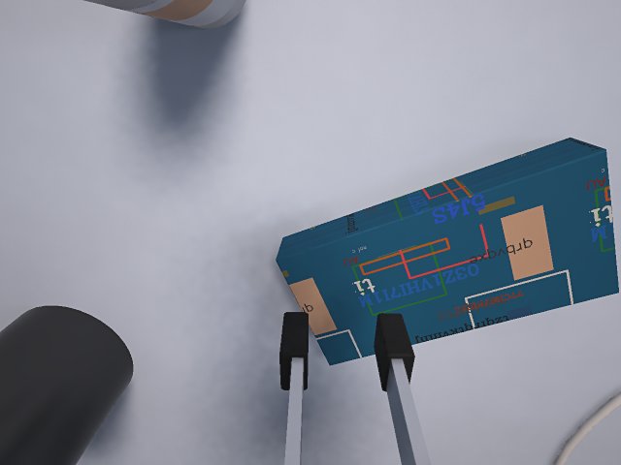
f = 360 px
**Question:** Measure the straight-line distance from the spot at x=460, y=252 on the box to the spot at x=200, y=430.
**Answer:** 0.249 meters.

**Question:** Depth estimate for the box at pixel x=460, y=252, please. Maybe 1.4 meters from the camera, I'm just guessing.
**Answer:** 0.178 meters.

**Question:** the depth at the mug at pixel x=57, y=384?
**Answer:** 0.207 meters.

